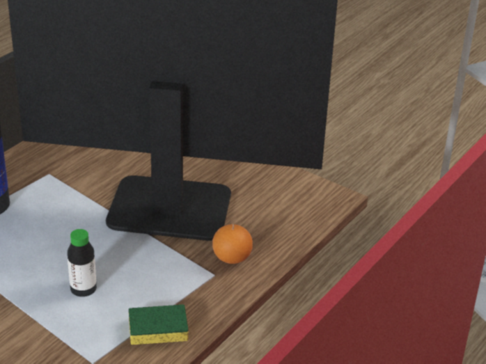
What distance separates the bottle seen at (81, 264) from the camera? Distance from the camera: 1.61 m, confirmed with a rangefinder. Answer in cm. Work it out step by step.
Depth ≈ 161.0 cm (from the question)
There's nothing to calculate: the depth is 161.0 cm.
